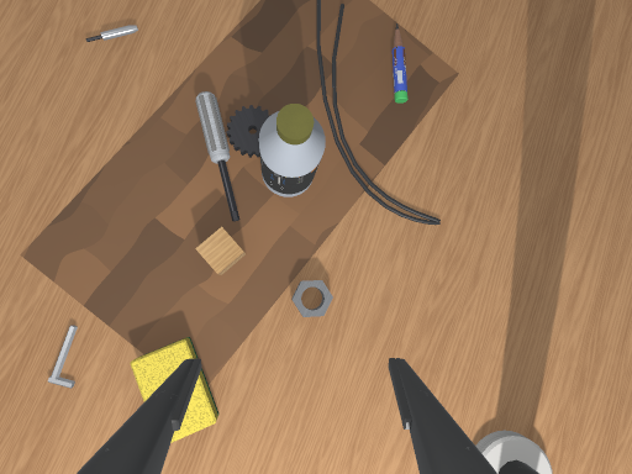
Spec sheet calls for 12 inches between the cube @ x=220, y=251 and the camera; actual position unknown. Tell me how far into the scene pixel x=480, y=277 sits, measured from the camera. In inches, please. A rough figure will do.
19
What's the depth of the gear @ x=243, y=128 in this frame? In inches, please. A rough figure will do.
18
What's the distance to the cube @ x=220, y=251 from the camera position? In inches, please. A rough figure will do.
17
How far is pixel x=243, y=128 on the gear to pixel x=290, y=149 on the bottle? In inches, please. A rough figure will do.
5
